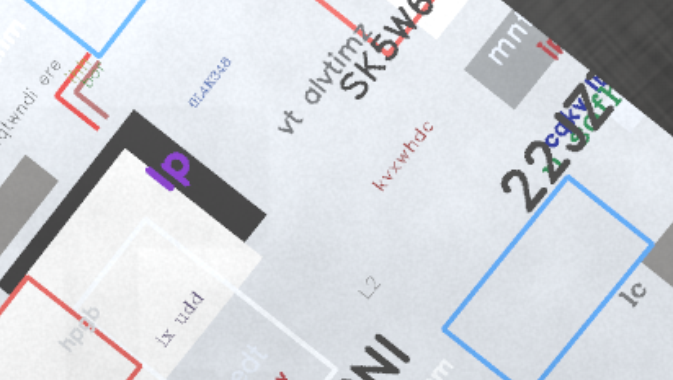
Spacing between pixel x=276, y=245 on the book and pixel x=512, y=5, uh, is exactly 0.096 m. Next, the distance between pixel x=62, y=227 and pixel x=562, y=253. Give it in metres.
0.138
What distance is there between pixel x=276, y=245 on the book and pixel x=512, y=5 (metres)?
0.096
